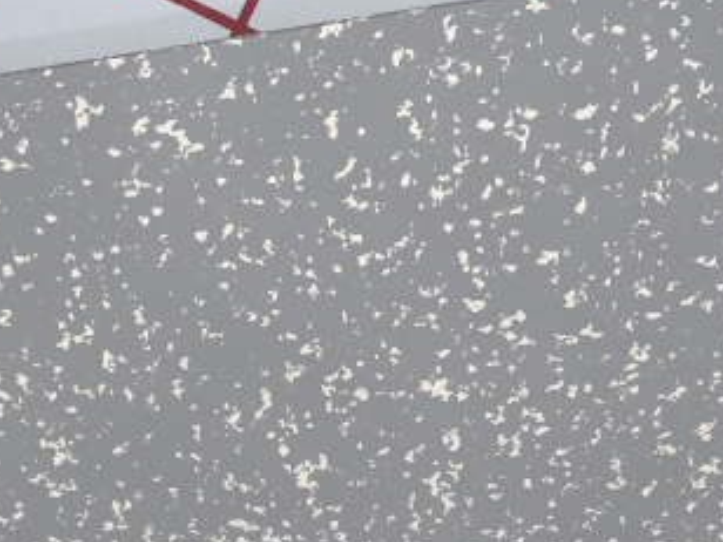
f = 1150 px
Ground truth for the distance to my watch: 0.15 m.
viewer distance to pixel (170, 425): 0.161 m
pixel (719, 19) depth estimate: 0.15 m
